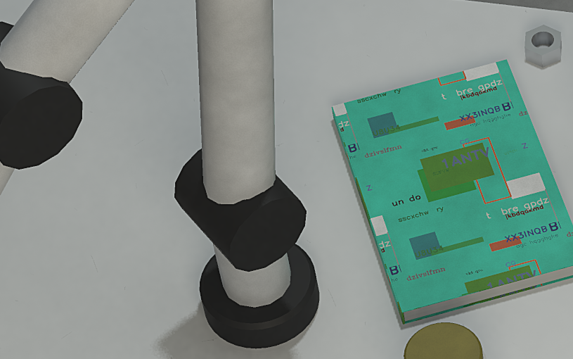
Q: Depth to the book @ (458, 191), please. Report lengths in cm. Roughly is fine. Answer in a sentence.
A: The distance between the lens and the book @ (458, 191) is 241 cm.
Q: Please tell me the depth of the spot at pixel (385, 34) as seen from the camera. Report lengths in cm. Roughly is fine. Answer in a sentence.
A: The z-distance from the camera to the spot at pixel (385, 34) is 256 cm.
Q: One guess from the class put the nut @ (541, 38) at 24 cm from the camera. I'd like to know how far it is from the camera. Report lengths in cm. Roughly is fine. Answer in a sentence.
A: In camera coordinates, the nut @ (541, 38) has a depth of 252 cm.
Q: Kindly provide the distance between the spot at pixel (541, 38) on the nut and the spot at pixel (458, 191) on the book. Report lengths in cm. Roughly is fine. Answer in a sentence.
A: The distance from the spot at pixel (541, 38) on the nut to the spot at pixel (458, 191) on the book is 20 cm.
